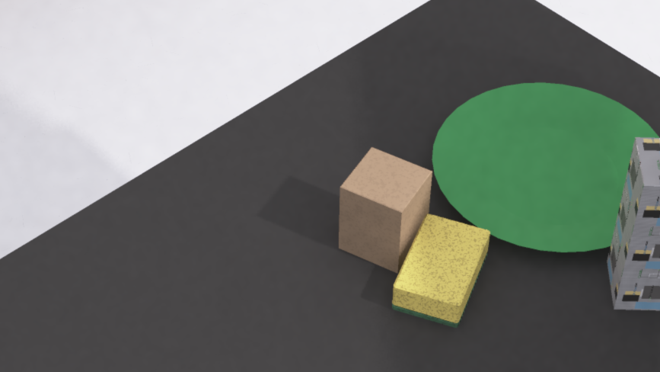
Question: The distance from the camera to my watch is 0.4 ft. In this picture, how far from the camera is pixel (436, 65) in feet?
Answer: 5.3 ft

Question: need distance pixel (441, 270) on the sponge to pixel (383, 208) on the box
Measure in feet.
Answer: 0.3 ft

